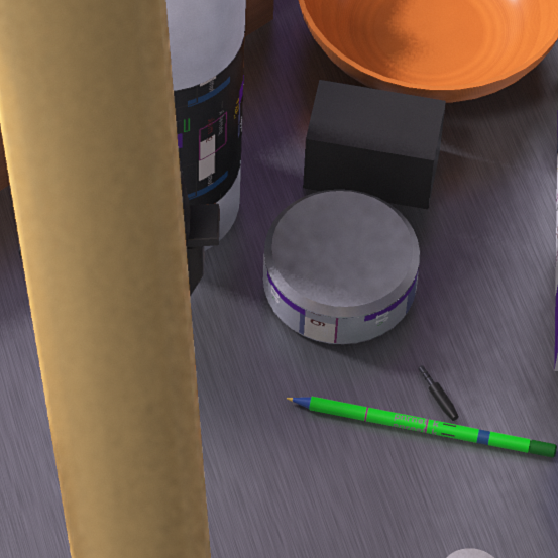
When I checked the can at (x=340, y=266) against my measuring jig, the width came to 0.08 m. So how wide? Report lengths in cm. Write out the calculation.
Actual size = 8.0 cm (as stated)
There's nothing to calculate: the width is 8.0 cm.
